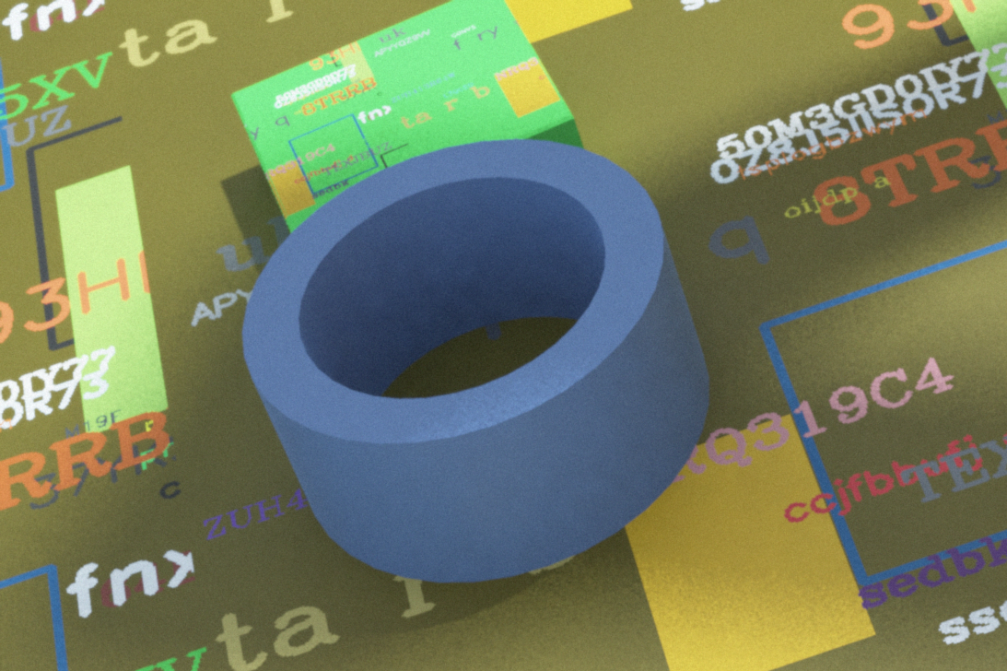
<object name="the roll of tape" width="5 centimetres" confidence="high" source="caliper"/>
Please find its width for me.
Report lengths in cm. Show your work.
Physical size: about 5.0 cm, as given
There's nothing to calculate: the width is 5.0 cm.
